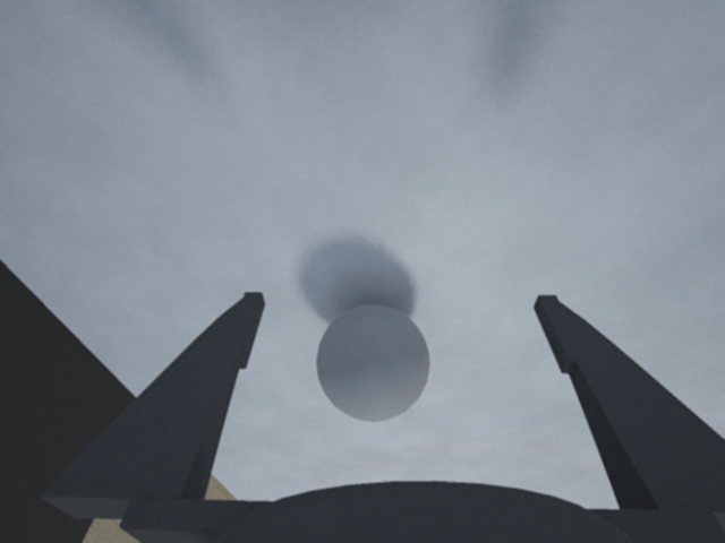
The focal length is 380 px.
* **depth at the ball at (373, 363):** 191 mm.
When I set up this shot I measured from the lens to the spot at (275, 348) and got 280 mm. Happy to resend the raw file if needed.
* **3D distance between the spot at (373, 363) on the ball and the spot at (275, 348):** 111 mm.
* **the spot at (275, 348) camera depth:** 280 mm.
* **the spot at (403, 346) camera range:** 201 mm.
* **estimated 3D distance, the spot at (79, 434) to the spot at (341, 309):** 609 mm.
